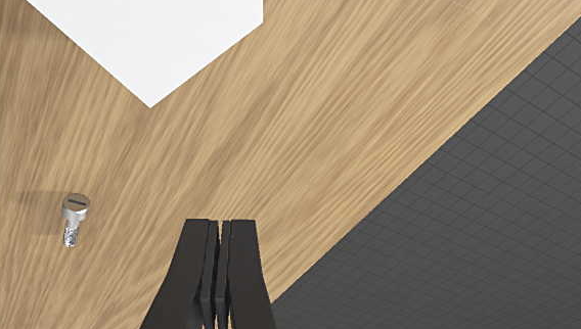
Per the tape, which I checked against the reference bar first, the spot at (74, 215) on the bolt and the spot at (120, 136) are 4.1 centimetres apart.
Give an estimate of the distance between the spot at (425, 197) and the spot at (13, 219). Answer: 89.7 centimetres
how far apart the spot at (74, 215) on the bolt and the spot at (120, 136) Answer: 4.1 centimetres
